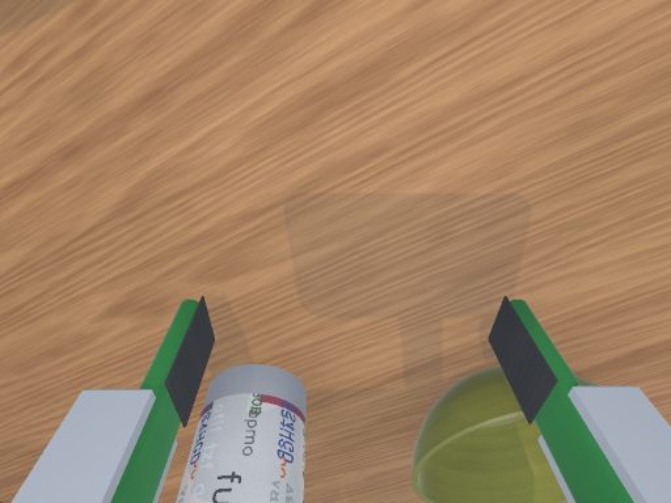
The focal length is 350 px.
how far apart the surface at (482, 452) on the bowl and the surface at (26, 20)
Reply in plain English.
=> I get 254 millimetres.
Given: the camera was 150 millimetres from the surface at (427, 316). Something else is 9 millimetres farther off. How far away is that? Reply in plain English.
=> Going by the figure you gave, it's 159 millimetres.
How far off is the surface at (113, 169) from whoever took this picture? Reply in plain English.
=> That's 107 millimetres.
